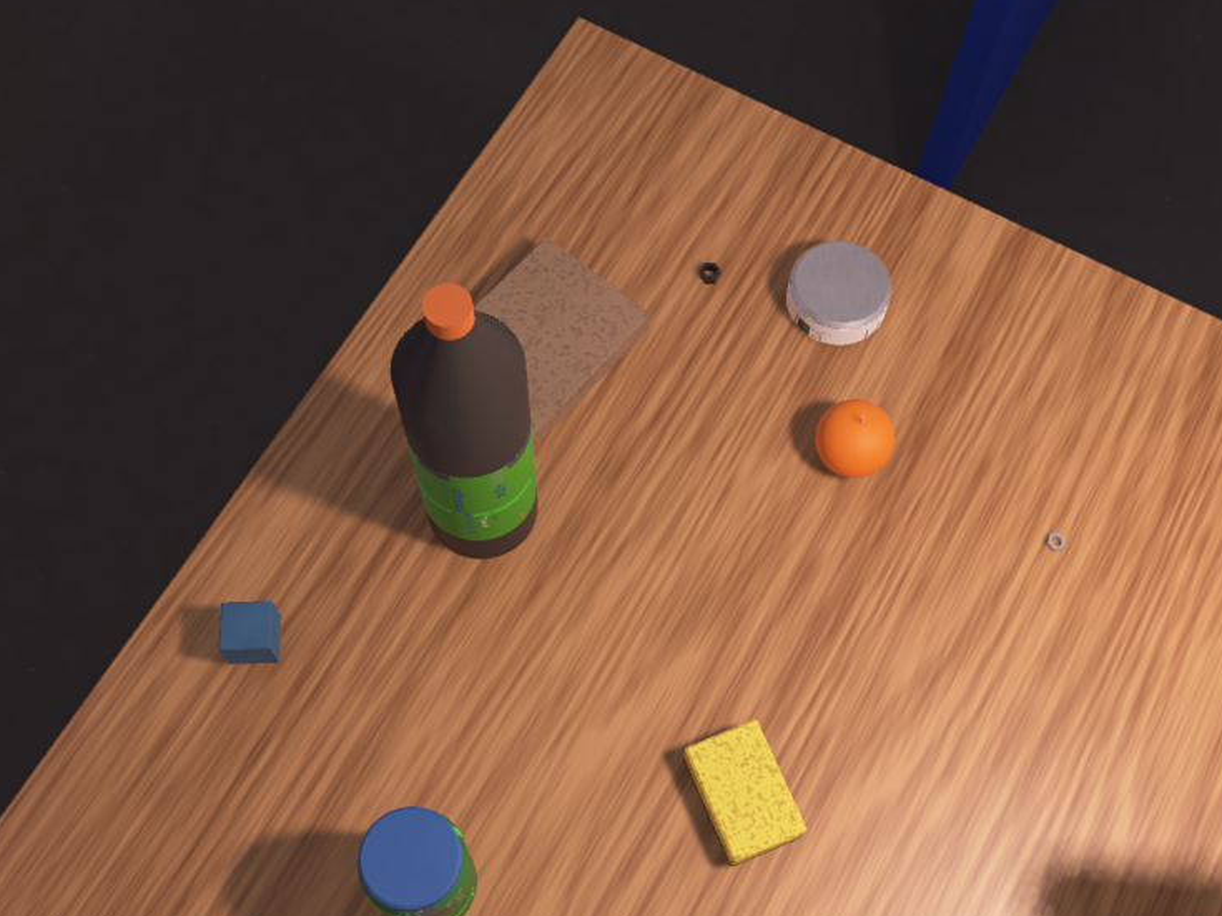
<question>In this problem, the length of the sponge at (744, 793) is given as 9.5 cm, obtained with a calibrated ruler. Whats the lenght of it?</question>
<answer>9.5 cm.</answer>
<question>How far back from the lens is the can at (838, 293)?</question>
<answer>That's 126.7 cm.</answer>
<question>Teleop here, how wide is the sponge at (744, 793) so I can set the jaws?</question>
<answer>6.1 cm wide.</answer>
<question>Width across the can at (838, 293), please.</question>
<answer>8.6 cm wide.</answer>
